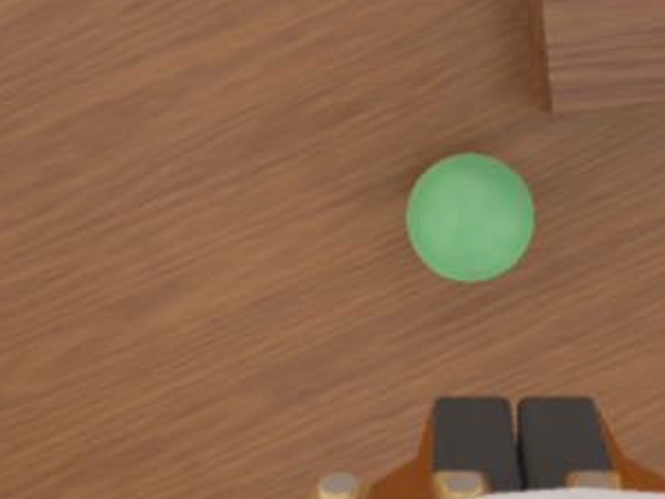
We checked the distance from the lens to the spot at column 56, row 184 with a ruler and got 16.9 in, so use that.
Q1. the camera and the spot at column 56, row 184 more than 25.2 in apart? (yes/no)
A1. no

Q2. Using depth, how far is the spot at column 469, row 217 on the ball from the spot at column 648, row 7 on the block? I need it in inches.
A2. 4 in

